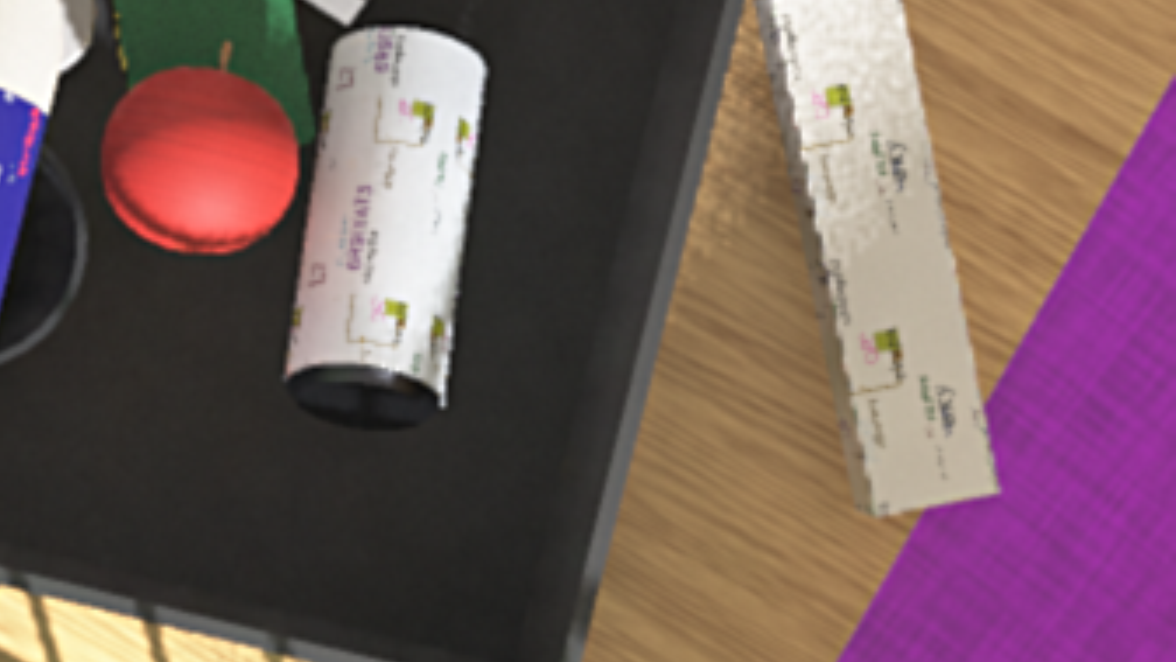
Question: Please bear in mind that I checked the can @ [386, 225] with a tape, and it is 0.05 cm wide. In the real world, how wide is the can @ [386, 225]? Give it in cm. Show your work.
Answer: 0.05 cm can't be right, so I'll go by the picture.
Depth ≈ 142.2 cm
Opposite edges: (309, 214), (461, 236)
Apparent span = sqrt((461 - 309)^2 + (236 - 214)^2) = 154 px
Focal length ≈ 4200 px
Real span = depth * apparent span / focal length = 142.2 * 154 / 4200 = 5.2 cm
